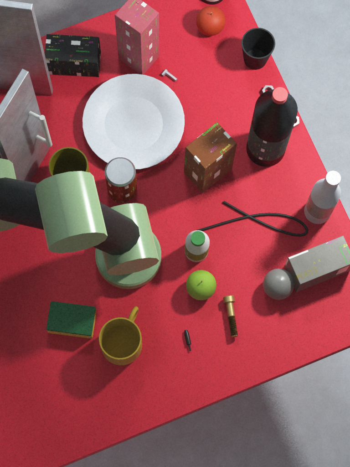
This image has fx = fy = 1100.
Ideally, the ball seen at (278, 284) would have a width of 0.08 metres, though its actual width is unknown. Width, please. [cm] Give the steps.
Depth ≈ 234.6 cm
Edges: (263, 284), (294, 284)
Apparent size = 294 - 263 = 31 px
Actual size = depth · apparent size / focal length = 234.6 · 31 / 1100 = 6.6 cm
